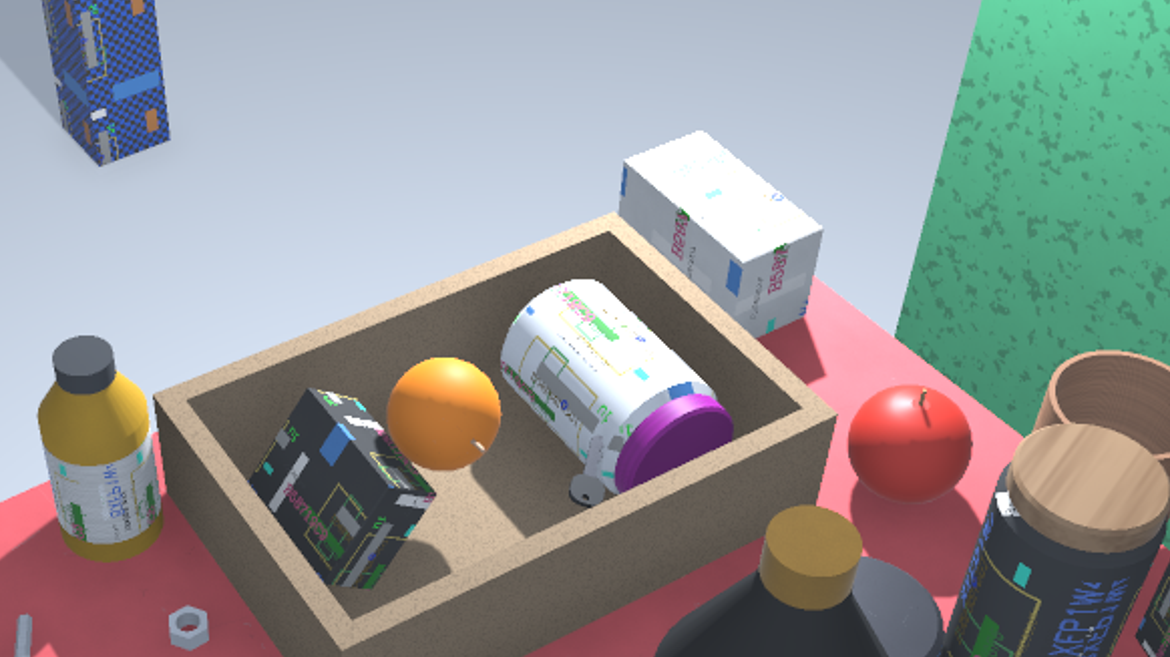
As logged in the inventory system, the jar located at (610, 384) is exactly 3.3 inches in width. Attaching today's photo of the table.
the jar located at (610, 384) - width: 3.3 inches
